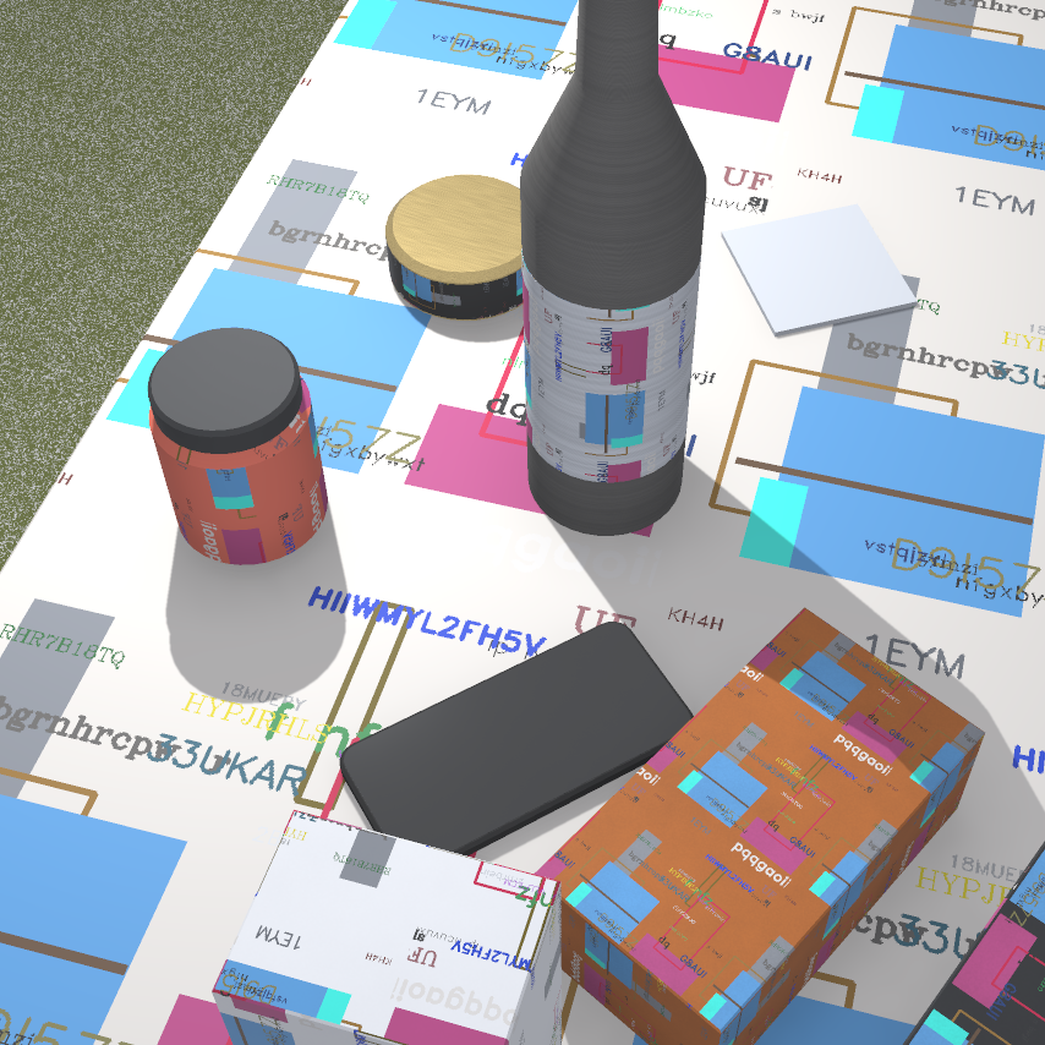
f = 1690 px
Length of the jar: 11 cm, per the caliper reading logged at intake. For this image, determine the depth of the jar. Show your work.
Real span ≈ 11.0 cm (given)
Endpoints: (210, 331), (267, 561)
Span in pixels = √((267 - 210)² + (561 - 331)²) = 237 px
Depth = focal length · real span / span in pixels = 1690 · 11.0 / 237 = 78.4 cm
